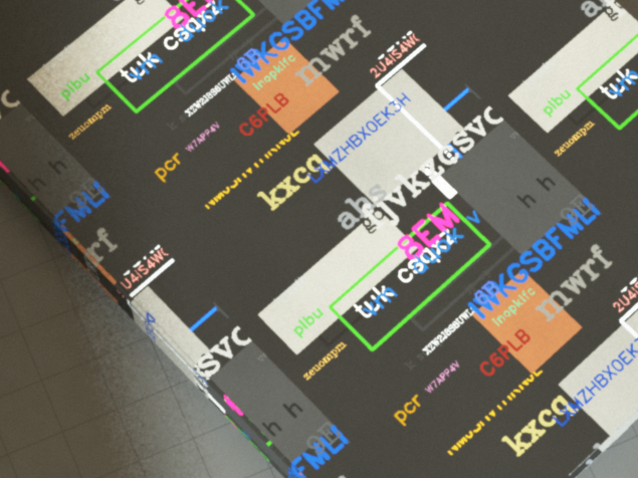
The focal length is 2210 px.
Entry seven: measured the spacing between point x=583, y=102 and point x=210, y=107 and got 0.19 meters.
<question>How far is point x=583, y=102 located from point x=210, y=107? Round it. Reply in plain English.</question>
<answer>The stated value is 0.19 meters.</answer>
